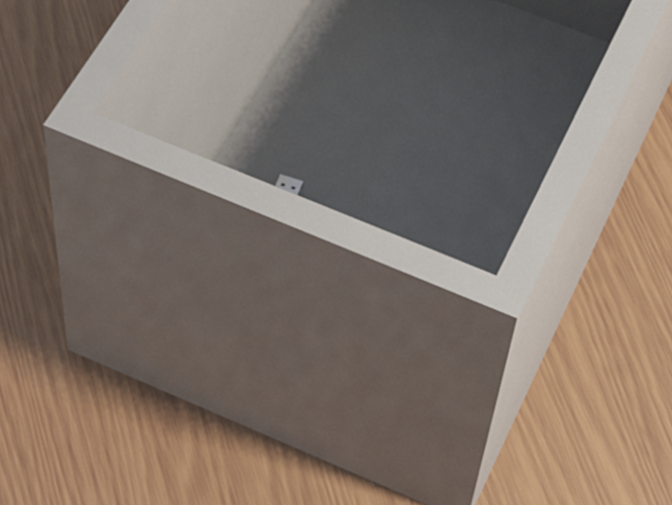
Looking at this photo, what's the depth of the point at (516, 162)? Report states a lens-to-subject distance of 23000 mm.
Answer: 23000 mm can't be right. It looks like about 988 mm.
